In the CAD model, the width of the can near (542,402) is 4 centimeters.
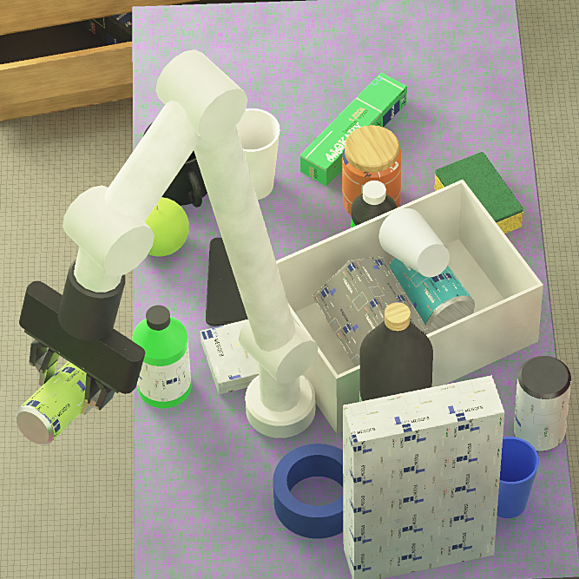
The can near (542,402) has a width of 4 centimeters.
